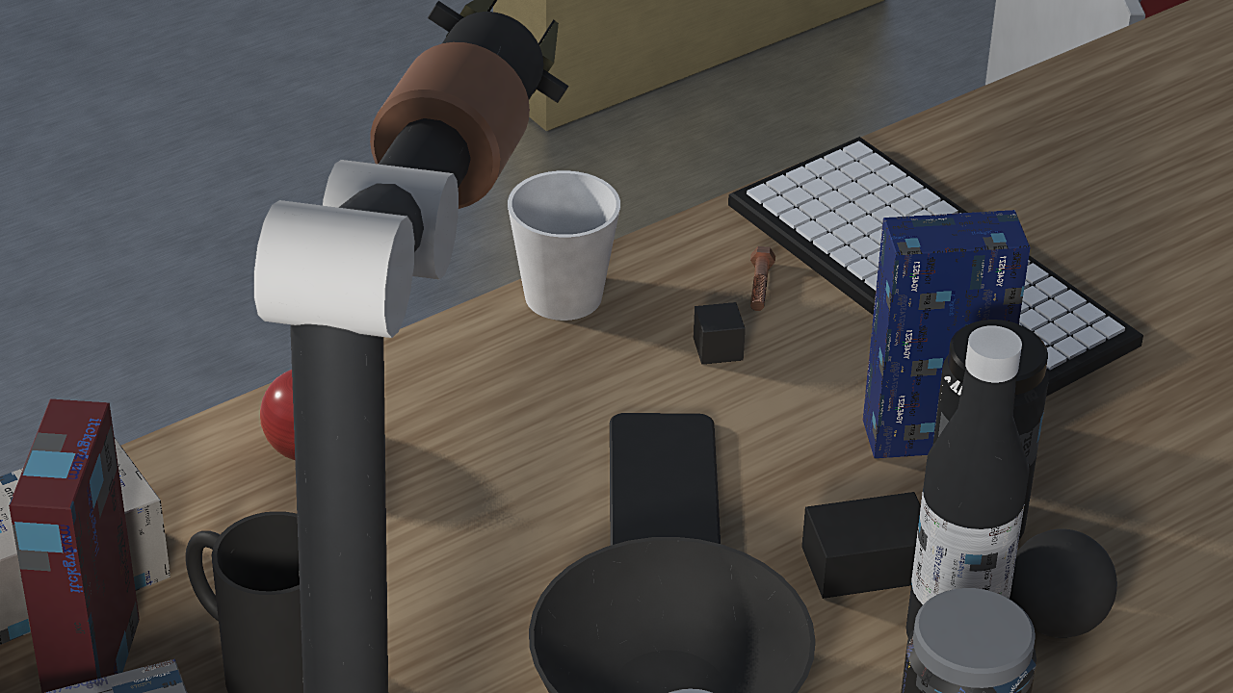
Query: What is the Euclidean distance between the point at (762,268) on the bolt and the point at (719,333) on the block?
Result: approx 0.1 m
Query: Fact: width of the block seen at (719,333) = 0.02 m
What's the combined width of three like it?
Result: It works out to 0.06 m.
